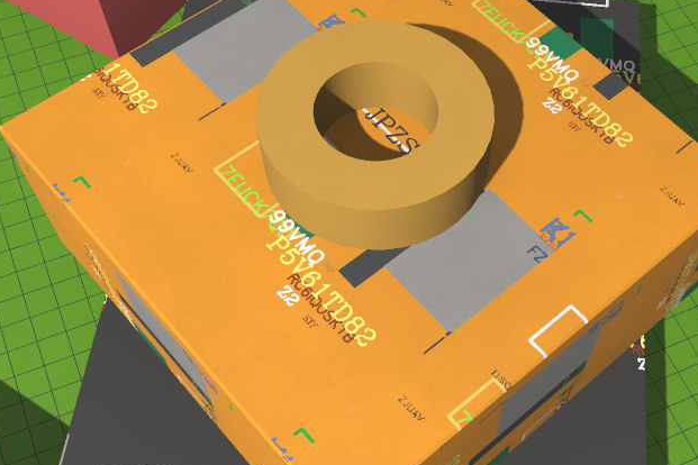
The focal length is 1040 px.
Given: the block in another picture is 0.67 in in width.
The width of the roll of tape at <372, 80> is 2.3 in.
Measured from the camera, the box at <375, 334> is 10.1 in away.
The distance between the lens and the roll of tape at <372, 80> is 11 in.
